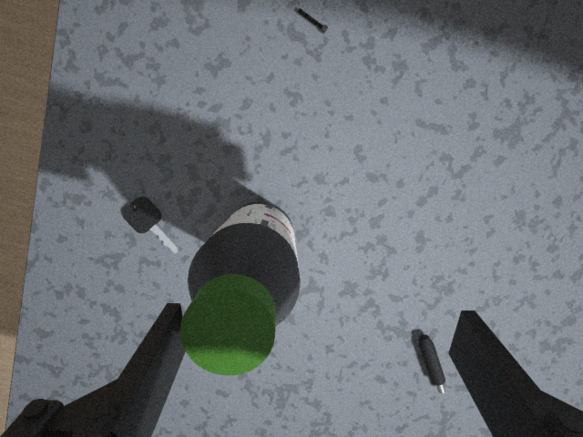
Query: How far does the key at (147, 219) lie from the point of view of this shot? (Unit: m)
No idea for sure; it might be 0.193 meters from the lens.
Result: approx. 0.231 meters
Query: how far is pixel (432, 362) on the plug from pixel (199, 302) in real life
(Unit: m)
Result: approx. 0.218 meters
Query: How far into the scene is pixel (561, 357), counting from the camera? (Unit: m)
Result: approx. 0.261 meters
